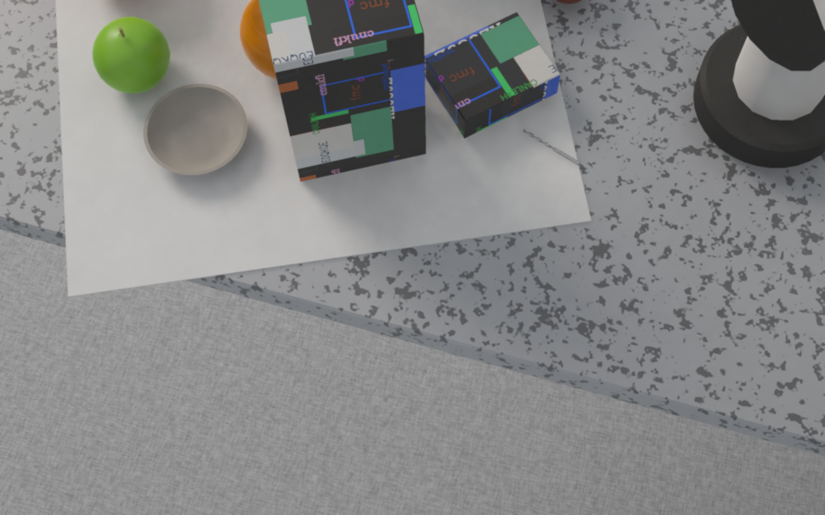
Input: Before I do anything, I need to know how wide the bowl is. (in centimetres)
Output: approx. 8 centimeters
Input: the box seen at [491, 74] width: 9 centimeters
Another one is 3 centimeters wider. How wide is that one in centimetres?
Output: 12 centimeters
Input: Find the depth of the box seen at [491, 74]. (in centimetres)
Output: approx. 96 centimeters
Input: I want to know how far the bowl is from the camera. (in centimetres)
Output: approx. 97 centimeters
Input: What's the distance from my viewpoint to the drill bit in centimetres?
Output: approx. 96 centimeters
